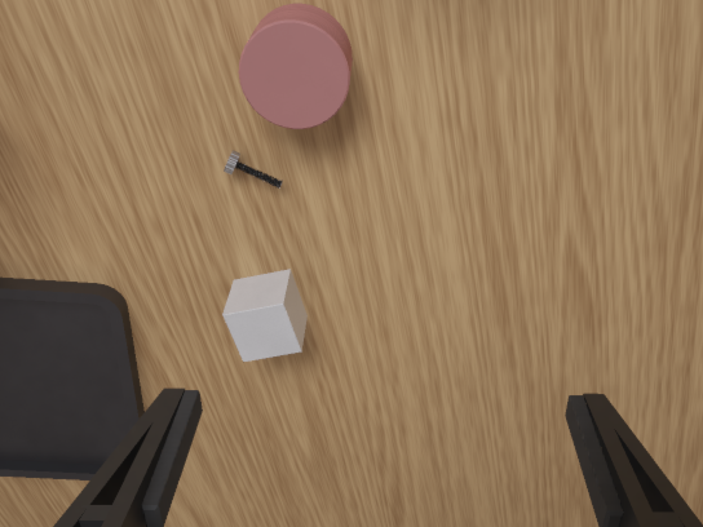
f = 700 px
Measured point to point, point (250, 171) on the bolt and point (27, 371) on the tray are 0.21 metres apart.
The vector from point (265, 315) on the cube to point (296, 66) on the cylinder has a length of 0.14 metres.
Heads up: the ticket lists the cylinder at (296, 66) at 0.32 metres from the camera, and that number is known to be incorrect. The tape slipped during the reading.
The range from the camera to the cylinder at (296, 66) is 0.31 metres.
